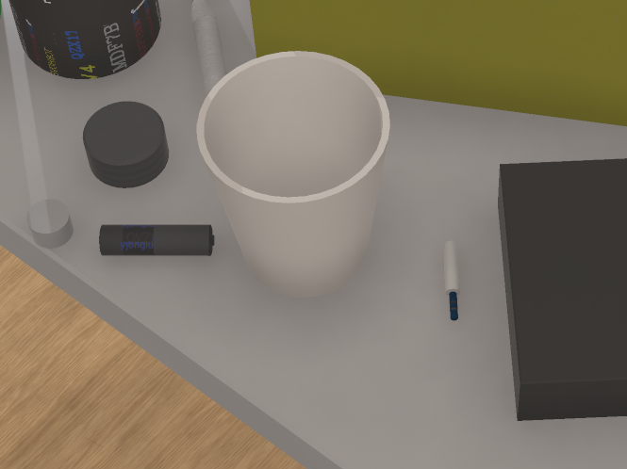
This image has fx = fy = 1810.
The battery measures 1.4 cm across.
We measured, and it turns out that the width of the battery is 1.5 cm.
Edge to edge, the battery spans 1.5 cm.
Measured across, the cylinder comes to 3.9 cm.
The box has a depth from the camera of 82.6 cm.
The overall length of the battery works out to 5.5 cm.
